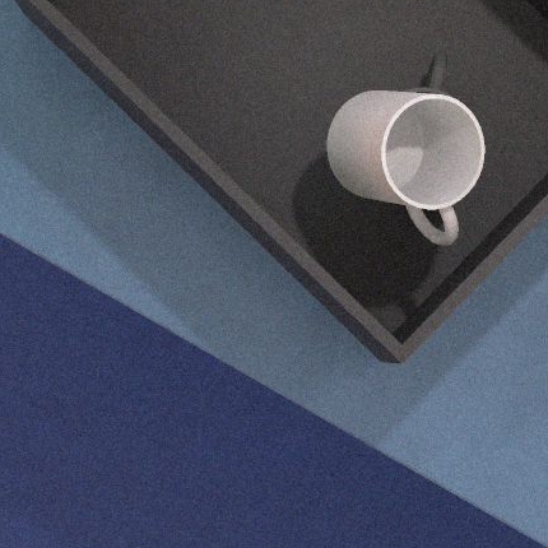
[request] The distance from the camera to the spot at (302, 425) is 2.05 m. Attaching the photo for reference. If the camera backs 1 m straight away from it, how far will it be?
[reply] That would be 3.05 m.
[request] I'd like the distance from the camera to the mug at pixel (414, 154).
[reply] Measured from the camera, the mug at pixel (414, 154) is 1.35 m away.
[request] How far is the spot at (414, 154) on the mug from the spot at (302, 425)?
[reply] Going straight from the spot at (414, 154) on the mug to the spot at (302, 425) covers 0.74 m.
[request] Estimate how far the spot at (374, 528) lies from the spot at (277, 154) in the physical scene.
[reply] The spot at (277, 154) and the spot at (374, 528) are 0.7 m apart.
